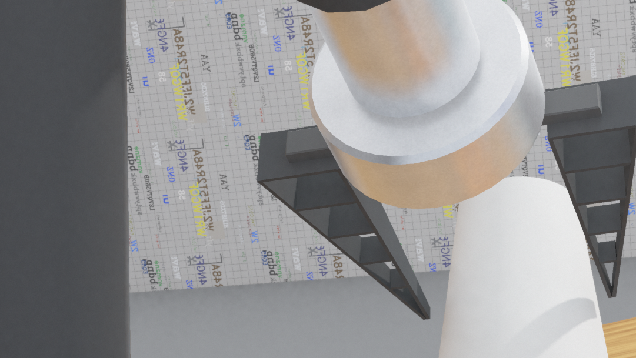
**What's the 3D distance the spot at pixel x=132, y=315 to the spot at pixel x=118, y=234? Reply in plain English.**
Measured in 3D, the distance from the spot at pixel x=132, y=315 to the spot at pixel x=118, y=234 is 3021 mm.

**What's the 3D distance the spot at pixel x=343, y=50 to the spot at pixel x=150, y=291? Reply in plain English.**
Taking depth into account, the spot at pixel x=343, y=50 and the spot at pixel x=150, y=291 are 3045 mm apart.

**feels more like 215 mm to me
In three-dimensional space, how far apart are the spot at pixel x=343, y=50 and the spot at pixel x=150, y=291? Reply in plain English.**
The Euclidean distance from the spot at pixel x=343, y=50 to the spot at pixel x=150, y=291 measures 3045 mm.

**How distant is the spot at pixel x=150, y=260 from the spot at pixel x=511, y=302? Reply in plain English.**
In the real scene, the spot at pixel x=511, y=302 and the spot at pixel x=150, y=260 are separated by 2887 mm, point to point.

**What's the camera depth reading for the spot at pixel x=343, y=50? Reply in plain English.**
The depth of the spot at pixel x=343, y=50 is 501 mm.

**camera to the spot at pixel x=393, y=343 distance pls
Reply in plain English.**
The camera sees the spot at pixel x=393, y=343 at a depth of 3133 mm.

